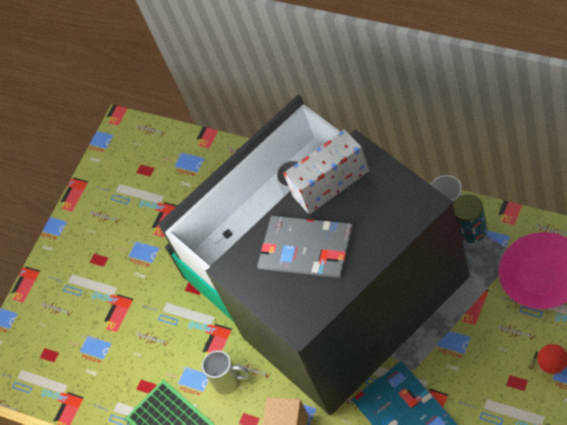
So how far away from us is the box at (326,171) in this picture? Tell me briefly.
Maybe 313 cm.
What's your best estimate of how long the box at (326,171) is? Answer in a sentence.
It's about 18 cm long.
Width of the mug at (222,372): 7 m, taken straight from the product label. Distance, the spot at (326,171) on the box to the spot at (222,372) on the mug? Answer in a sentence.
It comes to 61 cm.
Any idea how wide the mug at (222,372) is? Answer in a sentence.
It looks closer to 7 cm, so I'd double-check that 7 m.
